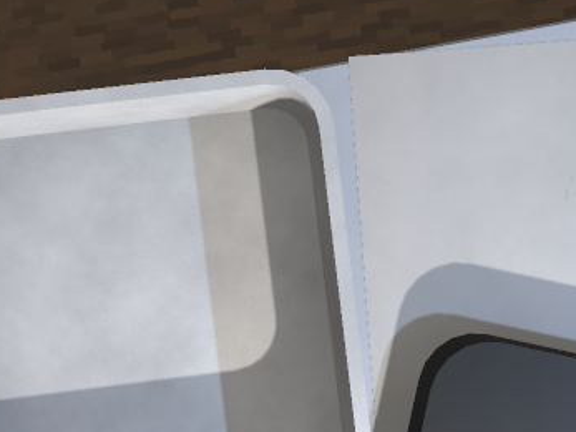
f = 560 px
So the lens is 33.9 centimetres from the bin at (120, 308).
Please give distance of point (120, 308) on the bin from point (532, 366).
approx. 25.5 centimetres
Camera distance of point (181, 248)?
approx. 34.1 centimetres
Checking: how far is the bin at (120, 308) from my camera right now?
33.9 centimetres
